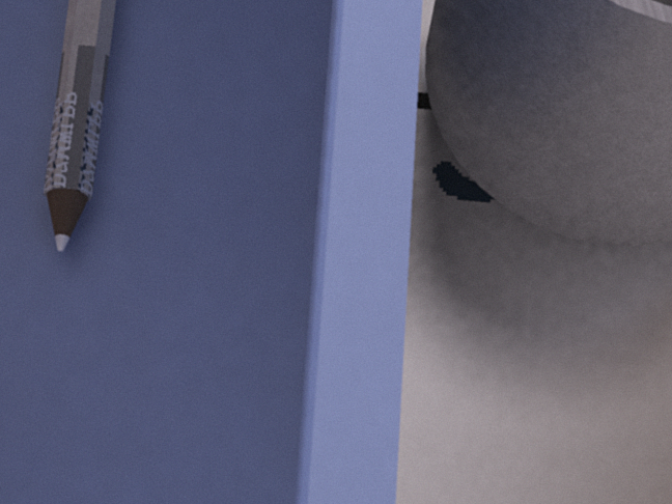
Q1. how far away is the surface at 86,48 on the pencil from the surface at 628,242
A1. approximately 12 centimeters

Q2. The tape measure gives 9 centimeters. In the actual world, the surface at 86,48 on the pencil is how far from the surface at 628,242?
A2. 9 centimeters

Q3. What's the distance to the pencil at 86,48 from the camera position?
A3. approximately 28 centimeters

